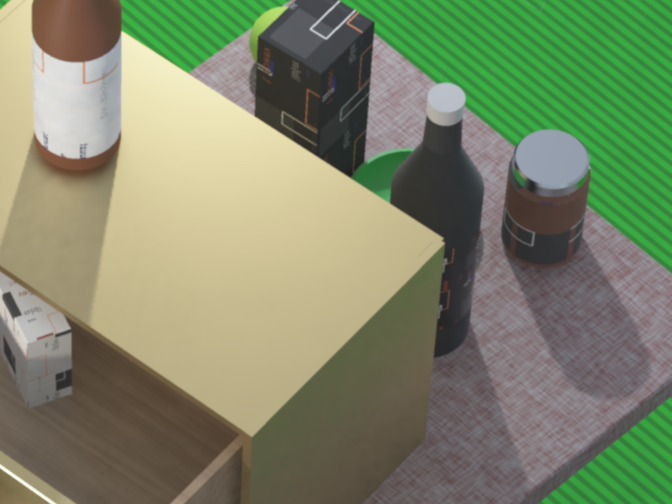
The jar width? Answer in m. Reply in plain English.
For the jar, the width is 0.07 m.
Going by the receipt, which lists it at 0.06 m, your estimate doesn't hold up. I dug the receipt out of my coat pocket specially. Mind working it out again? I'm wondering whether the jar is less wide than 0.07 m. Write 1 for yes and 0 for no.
1
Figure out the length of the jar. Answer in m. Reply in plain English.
The longest visible dimension of the jar is 0.11 m.
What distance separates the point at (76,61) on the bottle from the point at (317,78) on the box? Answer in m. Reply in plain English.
From the point at (76,61) on the bottle to the point at (317,78) on the box it is 0.28 m.
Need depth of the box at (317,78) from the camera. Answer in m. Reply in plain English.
The z-distance from the camera to the box at (317,78) is 3.15 m.
